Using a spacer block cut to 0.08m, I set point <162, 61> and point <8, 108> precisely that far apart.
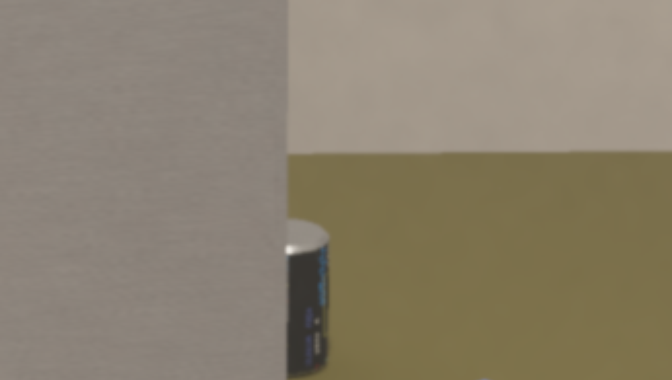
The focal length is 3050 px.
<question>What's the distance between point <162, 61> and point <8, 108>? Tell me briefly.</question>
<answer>No need to estimate: it's 0.08m.</answer>
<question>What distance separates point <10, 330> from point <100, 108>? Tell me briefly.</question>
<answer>I get 0.13m.</answer>
